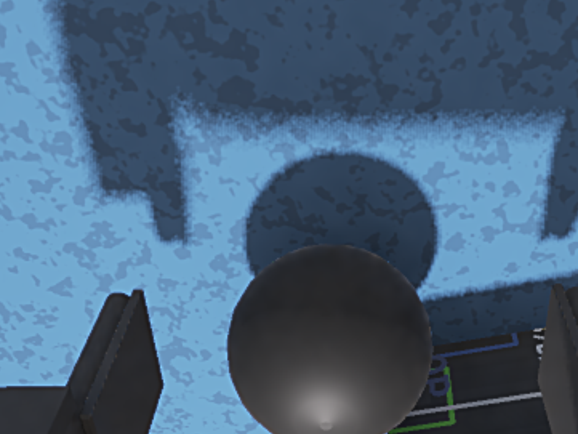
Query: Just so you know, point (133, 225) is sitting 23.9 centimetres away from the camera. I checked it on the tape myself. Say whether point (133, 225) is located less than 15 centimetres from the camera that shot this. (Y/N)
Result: N
